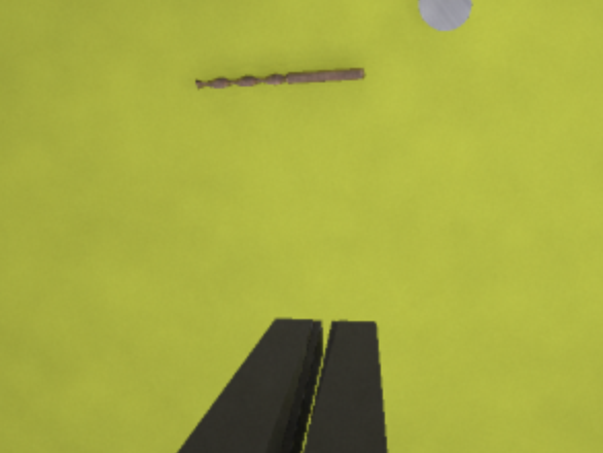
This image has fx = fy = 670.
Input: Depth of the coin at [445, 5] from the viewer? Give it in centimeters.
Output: Its depth is about 21.3 cm.
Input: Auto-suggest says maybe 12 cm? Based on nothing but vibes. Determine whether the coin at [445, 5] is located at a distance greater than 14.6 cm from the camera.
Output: Yes.
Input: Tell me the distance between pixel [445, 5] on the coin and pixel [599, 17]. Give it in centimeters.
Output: Just about 5.2 cm.
